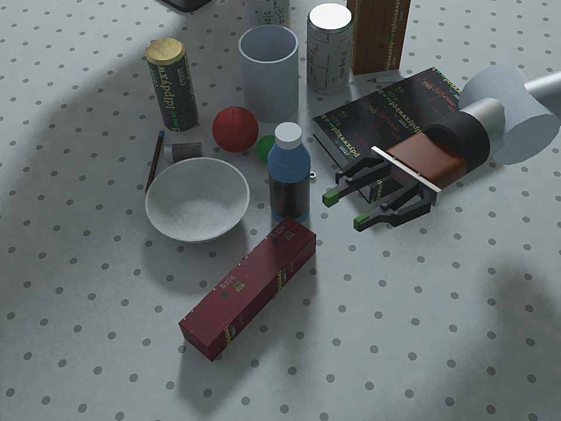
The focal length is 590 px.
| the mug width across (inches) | 3.1 |
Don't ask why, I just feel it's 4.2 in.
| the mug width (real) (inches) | 3.1 |
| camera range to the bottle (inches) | 26.9 |
